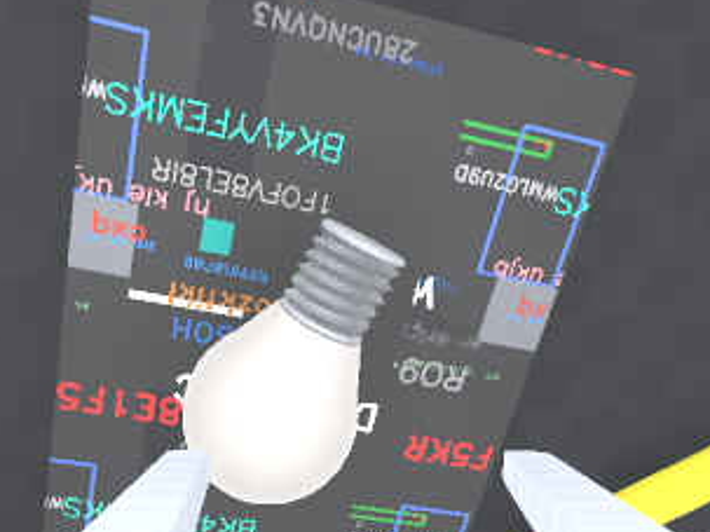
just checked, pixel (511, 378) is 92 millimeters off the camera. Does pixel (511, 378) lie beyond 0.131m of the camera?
no
